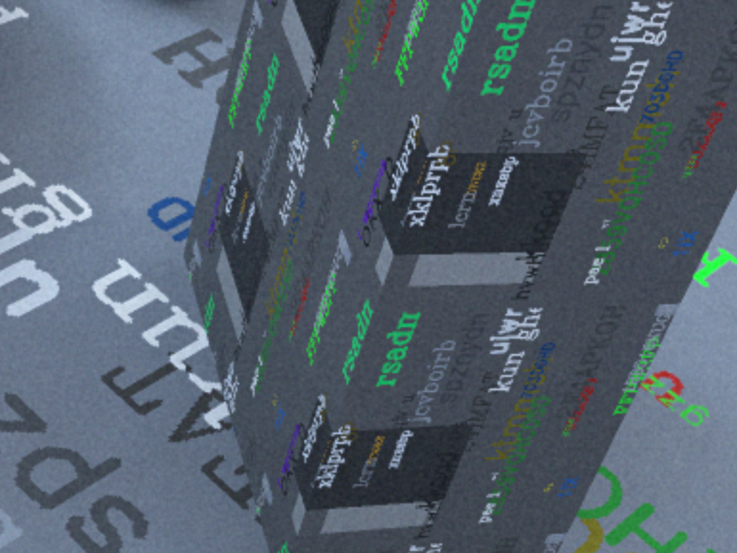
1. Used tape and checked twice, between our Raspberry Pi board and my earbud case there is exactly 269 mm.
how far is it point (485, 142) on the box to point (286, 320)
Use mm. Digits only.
78
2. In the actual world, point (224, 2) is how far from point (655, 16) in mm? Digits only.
231
